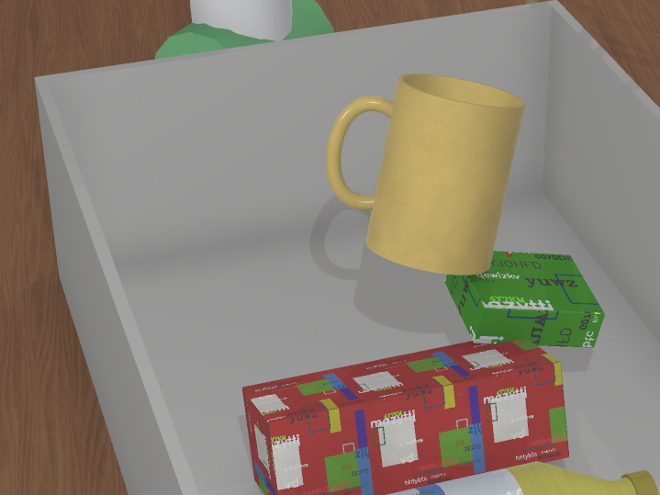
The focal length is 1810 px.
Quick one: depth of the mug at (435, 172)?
1140 millimeters.
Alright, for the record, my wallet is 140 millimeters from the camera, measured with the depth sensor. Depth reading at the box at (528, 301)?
1182 millimeters.
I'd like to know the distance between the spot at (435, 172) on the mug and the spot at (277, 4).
312 millimeters.
